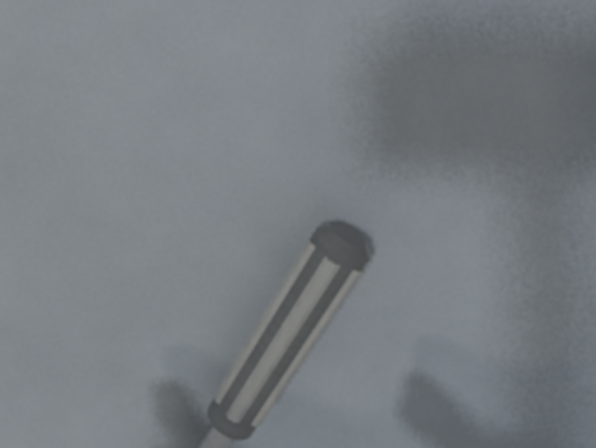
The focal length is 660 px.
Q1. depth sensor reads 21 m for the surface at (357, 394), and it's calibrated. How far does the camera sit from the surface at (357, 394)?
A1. Roughly 21 centimetres. The 21 m figure must have the wrong number or unit.

